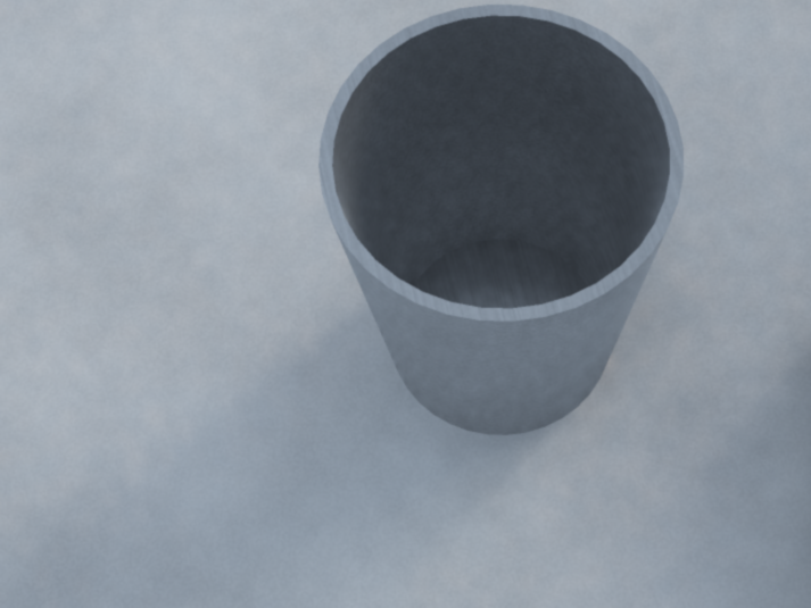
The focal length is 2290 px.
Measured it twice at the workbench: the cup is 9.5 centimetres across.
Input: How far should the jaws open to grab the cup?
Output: 9.5 centimetres
